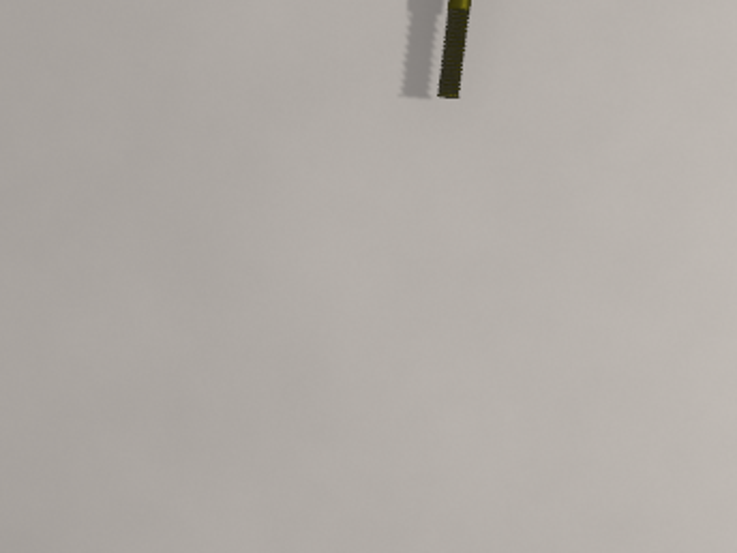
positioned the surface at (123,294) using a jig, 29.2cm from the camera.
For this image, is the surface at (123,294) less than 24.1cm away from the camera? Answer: no
